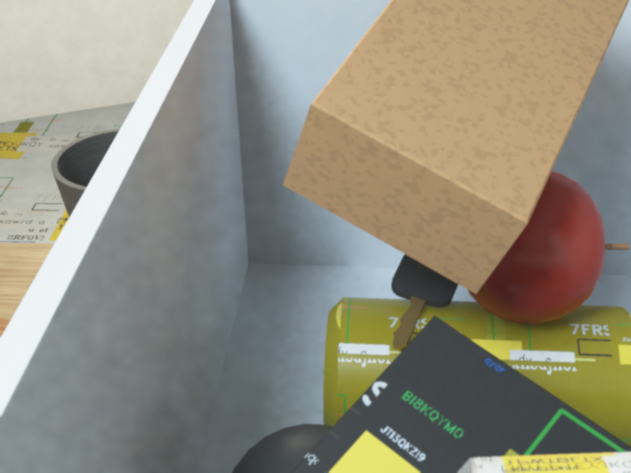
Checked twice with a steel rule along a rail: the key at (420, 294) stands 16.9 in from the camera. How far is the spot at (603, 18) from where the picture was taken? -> 15.3 in
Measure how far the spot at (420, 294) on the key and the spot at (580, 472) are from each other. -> 8.3 in
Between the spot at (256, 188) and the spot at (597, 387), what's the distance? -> 9.6 in
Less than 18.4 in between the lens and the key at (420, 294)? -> Yes
